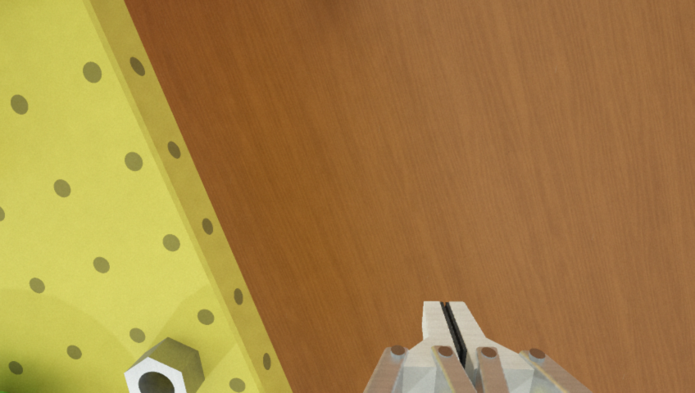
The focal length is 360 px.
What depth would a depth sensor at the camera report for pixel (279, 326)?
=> 39 inches.
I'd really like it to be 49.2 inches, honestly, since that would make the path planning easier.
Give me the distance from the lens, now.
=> 39 inches.
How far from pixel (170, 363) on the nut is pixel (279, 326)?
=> 33.8 inches.
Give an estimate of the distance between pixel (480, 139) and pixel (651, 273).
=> 20.3 inches.
